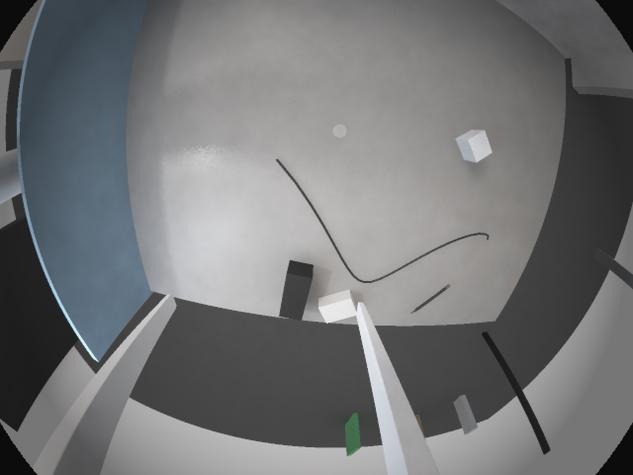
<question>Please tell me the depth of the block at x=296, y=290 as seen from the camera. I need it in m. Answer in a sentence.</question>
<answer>The distance between the lens and the block at x=296, y=290 is 0.403 meters.</answer>
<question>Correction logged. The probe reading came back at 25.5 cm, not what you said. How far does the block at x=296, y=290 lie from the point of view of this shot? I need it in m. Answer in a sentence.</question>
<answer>In camera coordinates, the block at x=296, y=290 has a depth of 0.255 meters.</answer>
